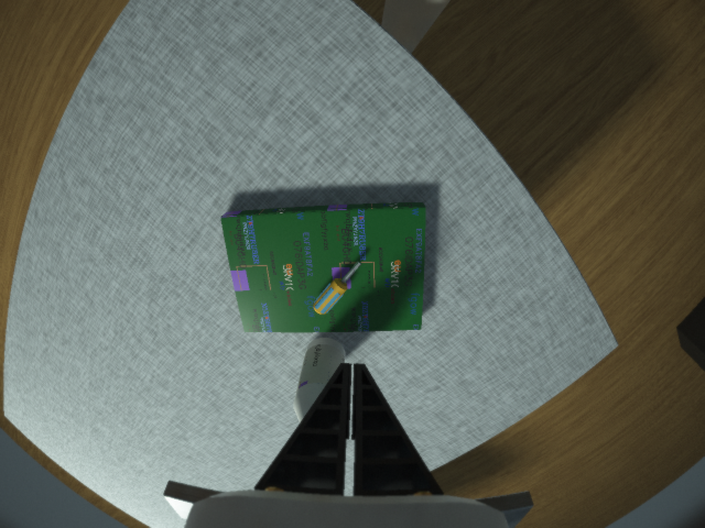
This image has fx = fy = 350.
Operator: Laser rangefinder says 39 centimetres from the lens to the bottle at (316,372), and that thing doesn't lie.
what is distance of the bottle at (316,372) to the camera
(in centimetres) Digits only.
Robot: 39
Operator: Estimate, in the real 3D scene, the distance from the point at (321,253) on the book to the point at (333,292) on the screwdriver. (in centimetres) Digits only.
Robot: 4
